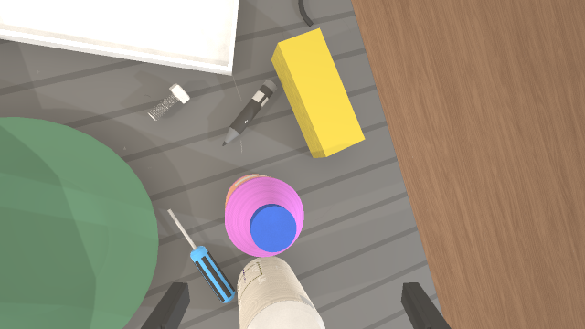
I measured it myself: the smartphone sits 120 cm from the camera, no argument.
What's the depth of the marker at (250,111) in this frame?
About 31.8 cm.

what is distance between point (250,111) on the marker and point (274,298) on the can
19 cm or so.

